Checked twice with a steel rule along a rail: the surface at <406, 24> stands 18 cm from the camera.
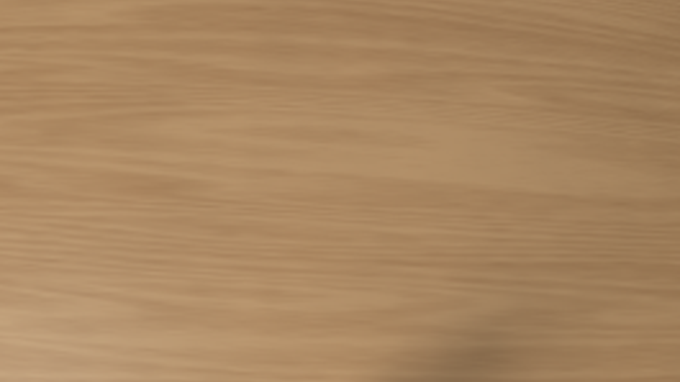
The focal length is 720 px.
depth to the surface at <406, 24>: 18 cm.
